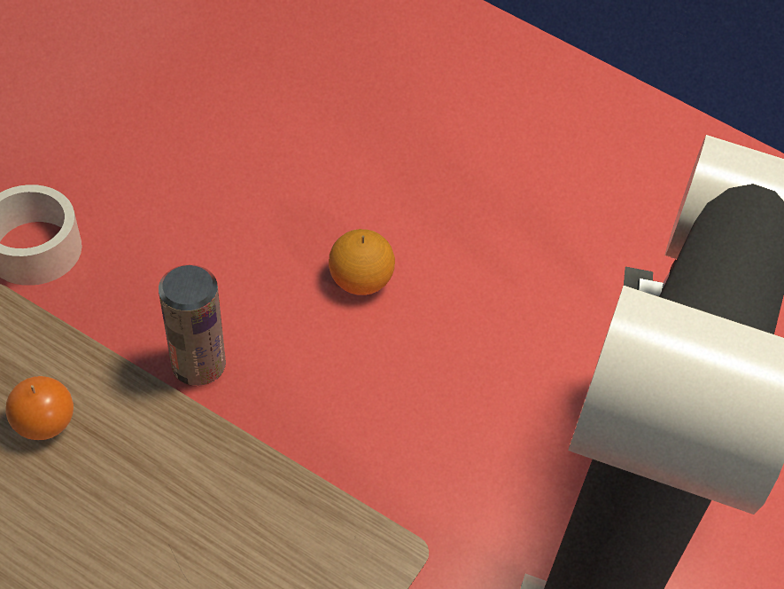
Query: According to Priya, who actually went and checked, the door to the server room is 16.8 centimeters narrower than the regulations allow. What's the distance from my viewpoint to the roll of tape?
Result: 126.8 centimeters
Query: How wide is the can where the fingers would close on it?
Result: 5.1 centimeters
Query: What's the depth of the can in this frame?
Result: 109.8 centimeters
